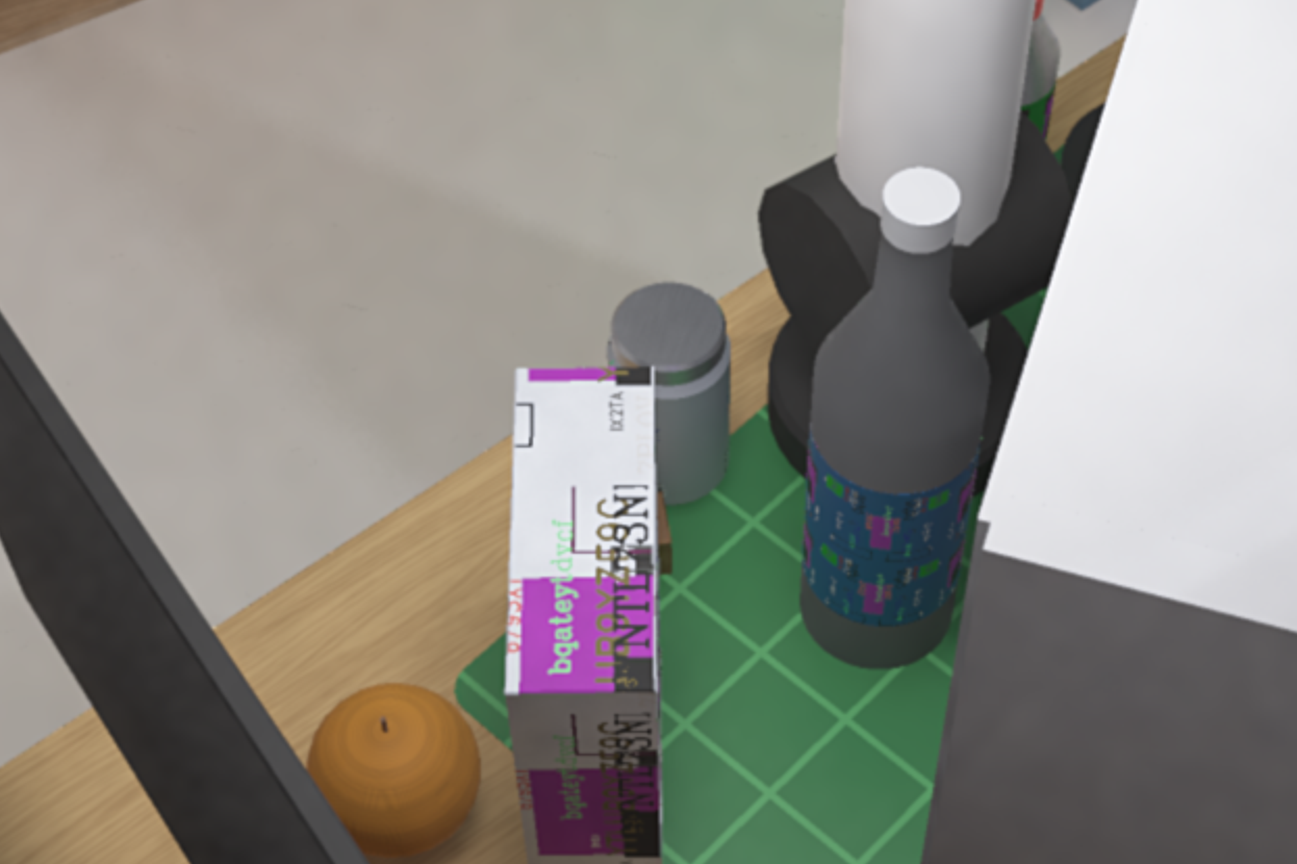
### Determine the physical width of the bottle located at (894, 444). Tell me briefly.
Something like 7.2 cm.

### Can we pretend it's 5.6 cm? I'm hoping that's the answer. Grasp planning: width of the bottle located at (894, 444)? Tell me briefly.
7.2 cm

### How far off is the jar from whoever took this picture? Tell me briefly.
Roughly 113.7 cm.

